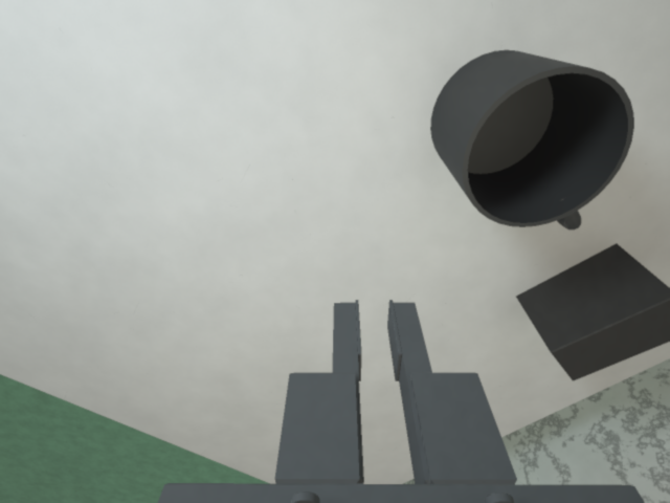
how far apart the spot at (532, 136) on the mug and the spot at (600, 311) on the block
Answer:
0.158 meters
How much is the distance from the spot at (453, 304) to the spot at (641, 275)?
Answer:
0.156 meters
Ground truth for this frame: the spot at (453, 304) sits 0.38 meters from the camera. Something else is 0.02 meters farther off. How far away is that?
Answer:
0.4 meters
